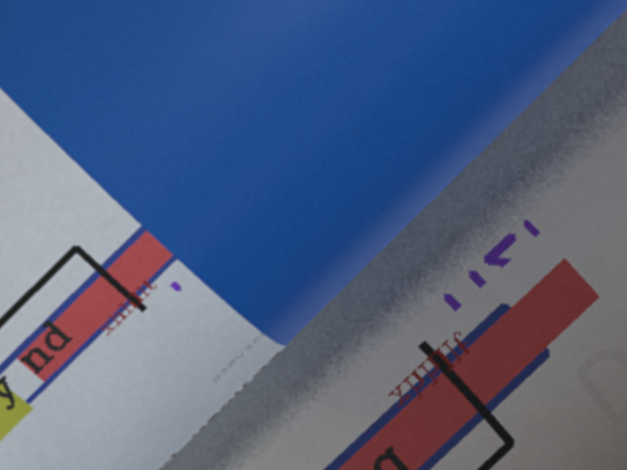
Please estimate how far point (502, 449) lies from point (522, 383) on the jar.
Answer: Point (522, 383) on the jar and point (502, 449) are 0.8 cm apart.
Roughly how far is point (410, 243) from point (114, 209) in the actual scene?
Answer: The 3D distance between point (410, 243) and point (114, 209) comes to 7.7 cm.
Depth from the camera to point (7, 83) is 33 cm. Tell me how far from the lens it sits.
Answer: Point (7, 83) is at a depth of 33 cm.
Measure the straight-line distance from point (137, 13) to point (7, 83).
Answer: A string stretched from point (137, 13) to point (7, 83) would measure 1.5 cm.
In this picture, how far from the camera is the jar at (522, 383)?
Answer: The camera depth at the jar at (522, 383) is 40.7 cm.
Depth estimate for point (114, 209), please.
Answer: Point (114, 209) sits 33.6 cm from the camera.
